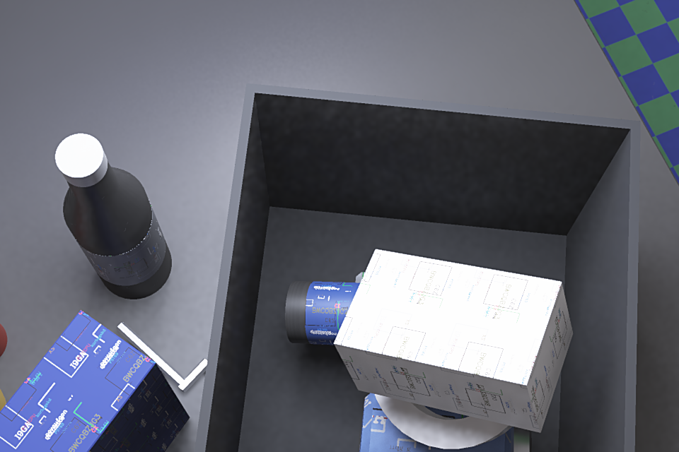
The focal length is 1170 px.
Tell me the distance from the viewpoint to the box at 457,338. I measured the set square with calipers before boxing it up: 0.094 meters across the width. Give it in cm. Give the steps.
Real span ~ 9.3 cm
Opposite edges: (437, 407), (470, 266)
Span in the image = sqrt((470 - 437)**2 + (407 - 266)**2) = 145 px
Depth = focal length * real span / span in the image = 1170 * 9.3 / 145 = 75.0 cm
